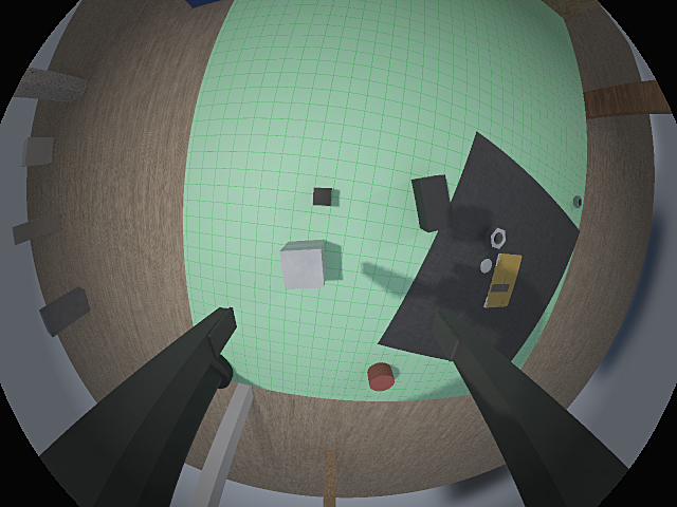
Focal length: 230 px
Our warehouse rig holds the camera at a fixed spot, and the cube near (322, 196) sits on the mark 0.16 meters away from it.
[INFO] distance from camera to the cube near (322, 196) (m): 0.16
